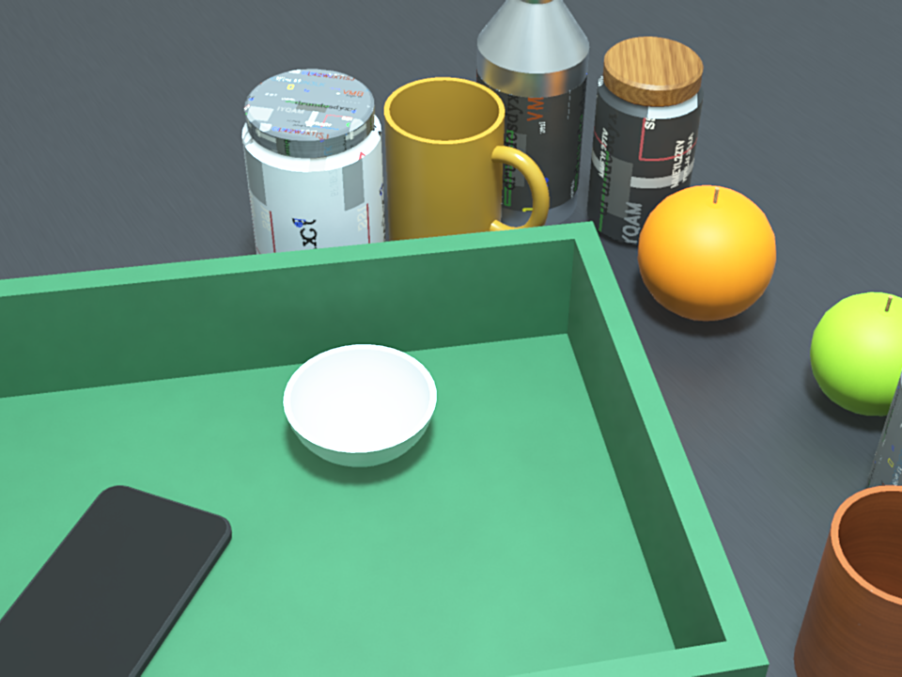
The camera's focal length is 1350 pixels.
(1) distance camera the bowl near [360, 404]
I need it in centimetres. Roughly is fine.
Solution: about 75 cm
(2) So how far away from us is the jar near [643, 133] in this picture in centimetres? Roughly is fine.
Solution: about 81 cm
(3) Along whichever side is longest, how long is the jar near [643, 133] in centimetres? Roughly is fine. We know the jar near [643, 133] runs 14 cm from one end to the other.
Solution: 14 cm
